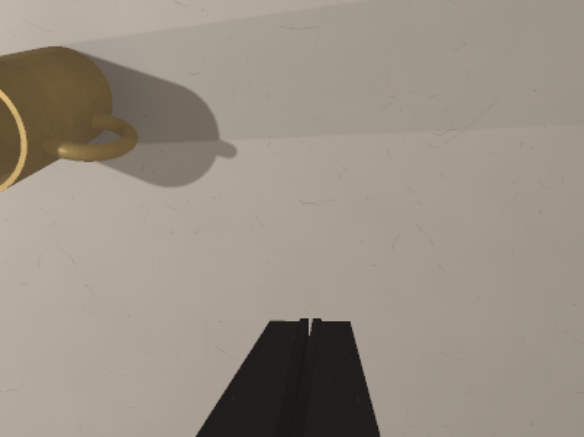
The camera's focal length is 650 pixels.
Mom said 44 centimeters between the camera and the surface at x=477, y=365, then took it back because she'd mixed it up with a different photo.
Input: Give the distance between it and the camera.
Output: 49 centimeters.
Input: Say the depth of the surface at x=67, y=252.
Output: 49.8 centimeters.
